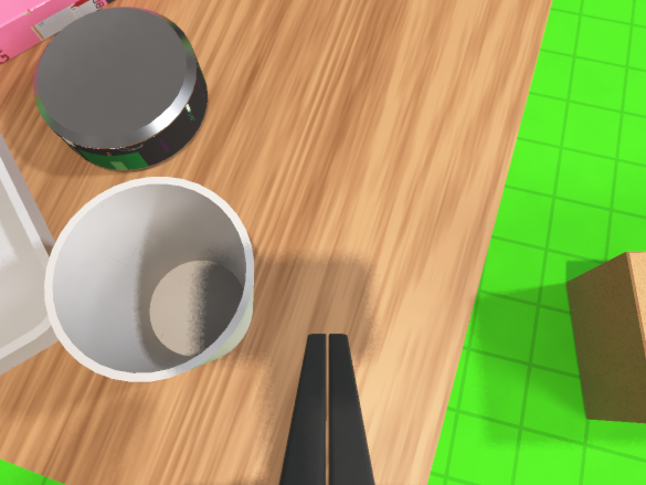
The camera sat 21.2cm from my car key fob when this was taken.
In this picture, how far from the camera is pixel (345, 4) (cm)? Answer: Along the camera's viewing axis, pixel (345, 4) is 32.4 centimetres out.
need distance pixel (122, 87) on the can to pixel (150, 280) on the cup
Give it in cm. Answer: The direct distance between pixel (122, 87) on the can and pixel (150, 280) on the cup works out to 9.9 centimetres.
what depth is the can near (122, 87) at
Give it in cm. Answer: In camera coordinates, the can near (122, 87) has a depth of 27 centimetres.
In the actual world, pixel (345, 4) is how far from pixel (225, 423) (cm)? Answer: The segment joining pixel (345, 4) and pixel (225, 423) has a length of 24.9 centimetres.
